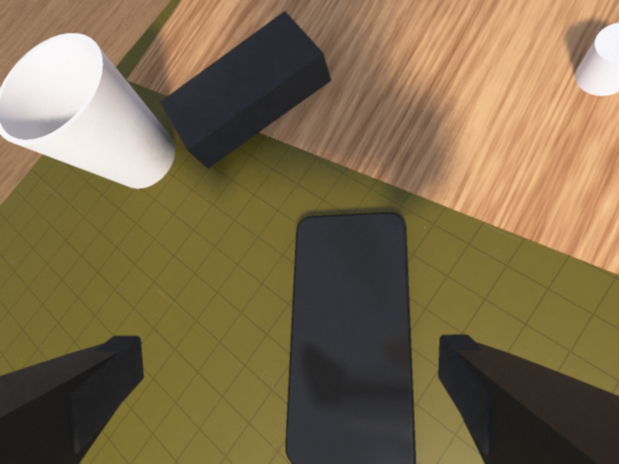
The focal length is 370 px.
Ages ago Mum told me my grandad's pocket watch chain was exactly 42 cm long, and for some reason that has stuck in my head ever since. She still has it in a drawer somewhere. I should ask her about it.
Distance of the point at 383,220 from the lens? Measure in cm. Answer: 23 cm
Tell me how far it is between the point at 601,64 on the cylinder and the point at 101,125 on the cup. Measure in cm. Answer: 29.4 cm
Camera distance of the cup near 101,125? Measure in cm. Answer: 22.3 cm
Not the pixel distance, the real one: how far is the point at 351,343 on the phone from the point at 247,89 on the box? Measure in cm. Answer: 18.5 cm
